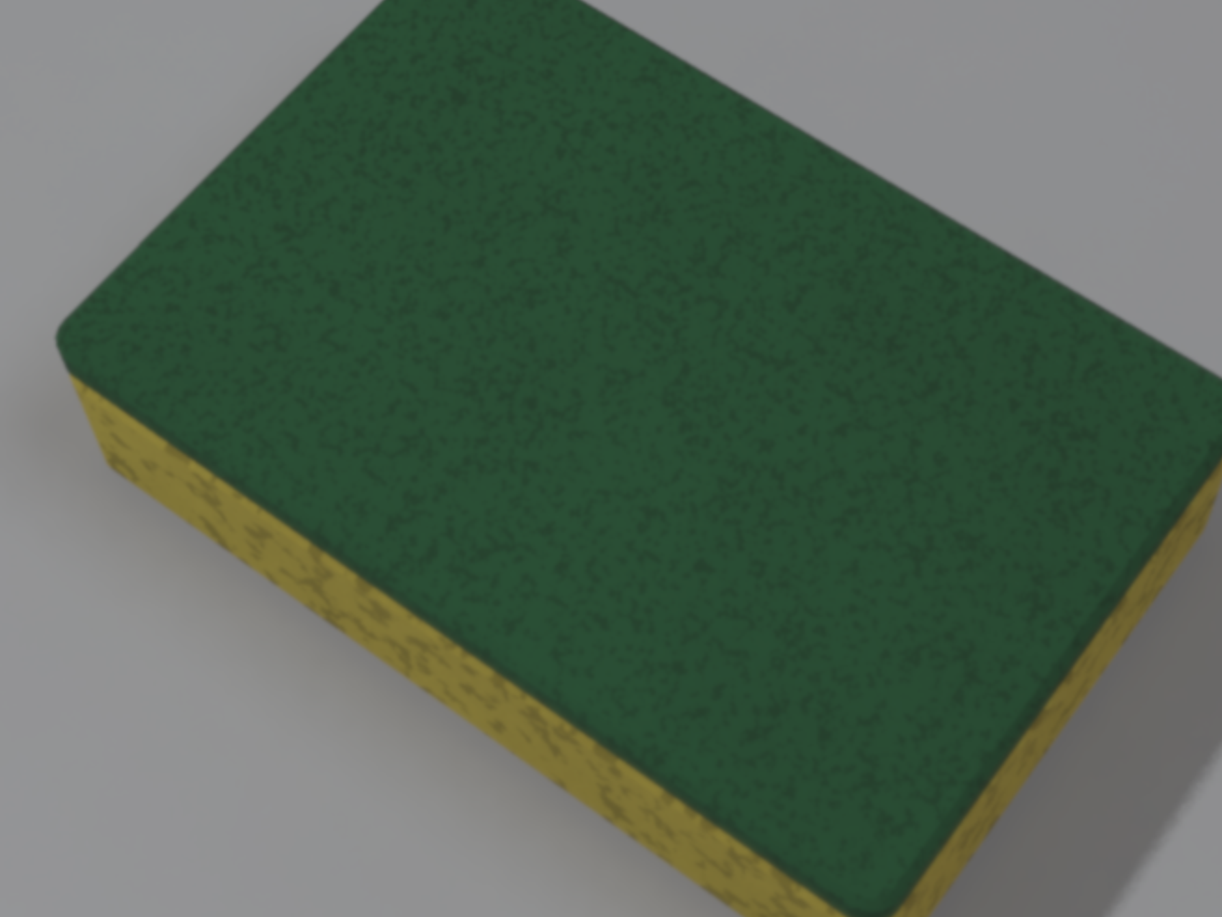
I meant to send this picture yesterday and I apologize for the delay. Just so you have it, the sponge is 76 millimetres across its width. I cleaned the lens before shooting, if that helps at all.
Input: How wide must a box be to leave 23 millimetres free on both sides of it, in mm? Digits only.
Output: 122
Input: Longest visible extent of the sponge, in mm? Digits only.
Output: 113
